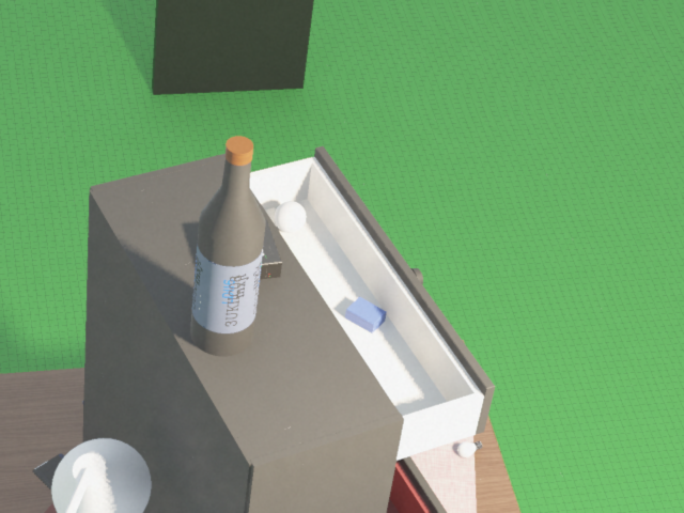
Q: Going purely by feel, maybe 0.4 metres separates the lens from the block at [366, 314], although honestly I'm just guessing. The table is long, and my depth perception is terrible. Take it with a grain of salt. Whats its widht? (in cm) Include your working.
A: Distance ≈ 250.8 cm
Edge pixels: (349, 306), (381, 324)
Apparent size = √((381 − 349)² + (324 − 306)²) = 37 px
Focal length ≈ 1940 px
True size = distance × apparent size / focal length = 250.8 × 37 / 1940 = 4.8 cm
